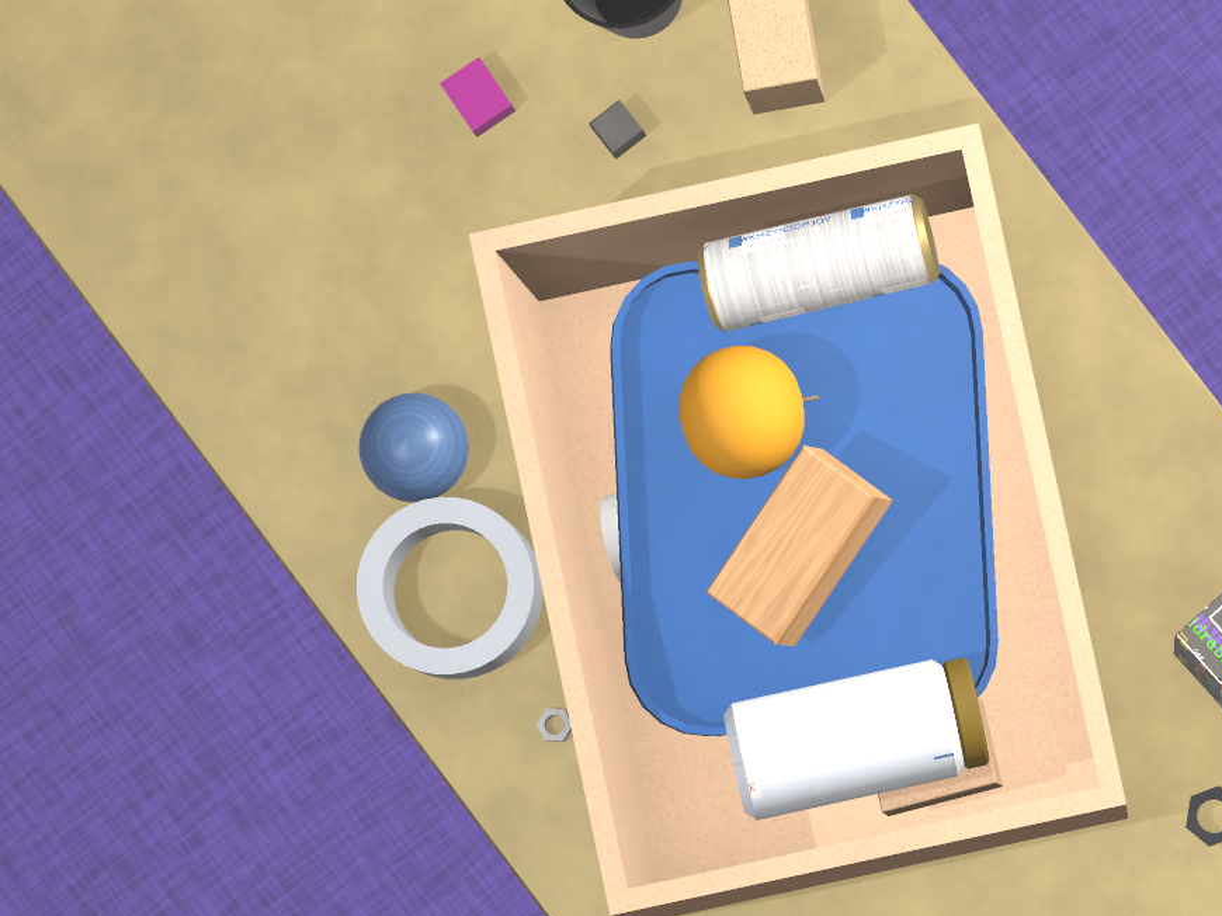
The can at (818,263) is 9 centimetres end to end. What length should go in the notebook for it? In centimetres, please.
9
